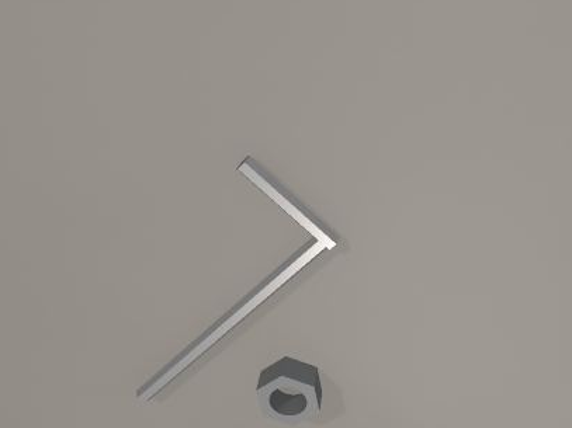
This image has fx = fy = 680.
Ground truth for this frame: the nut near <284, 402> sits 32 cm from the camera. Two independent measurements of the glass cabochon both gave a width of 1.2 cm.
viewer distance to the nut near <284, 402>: 32 cm
